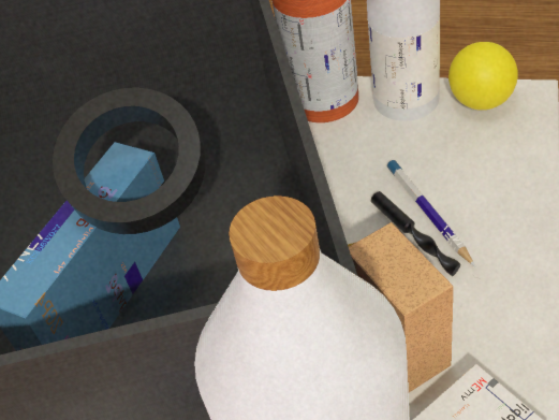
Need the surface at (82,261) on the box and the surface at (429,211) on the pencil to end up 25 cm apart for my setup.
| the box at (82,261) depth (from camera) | 59 cm |
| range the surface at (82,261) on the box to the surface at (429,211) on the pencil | 28 cm |
